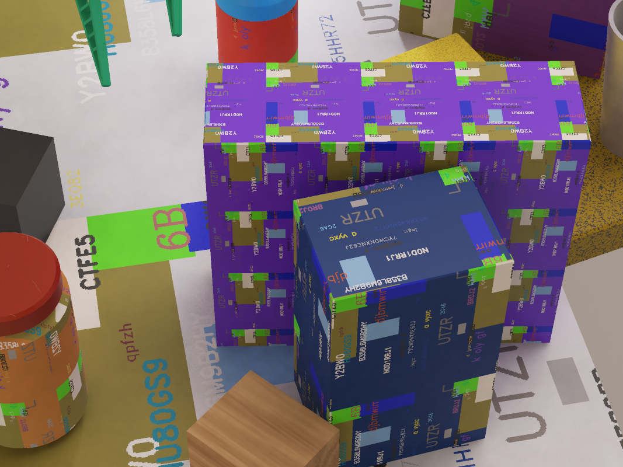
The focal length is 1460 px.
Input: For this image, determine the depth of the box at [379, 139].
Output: 75 cm
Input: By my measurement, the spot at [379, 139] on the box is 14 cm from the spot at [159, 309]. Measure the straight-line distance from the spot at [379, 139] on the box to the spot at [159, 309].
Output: 14 cm
